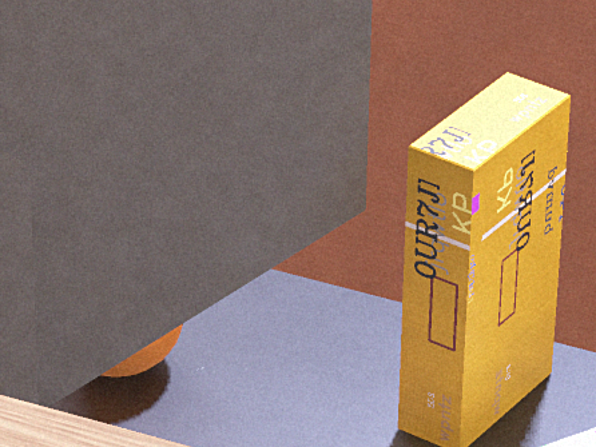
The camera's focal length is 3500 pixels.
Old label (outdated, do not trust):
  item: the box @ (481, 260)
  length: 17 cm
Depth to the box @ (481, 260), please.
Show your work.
Physical size: about 18.8 cm
Opposite edges: (467, 446), (492, 84)
Size in pixels = sqrt((492 - 467)^2 + (446 - 84)^2) = 363 px
Depth = focal length * physical size / size in pixels = 3500 * 18.8 / 363 = 181.3 cm
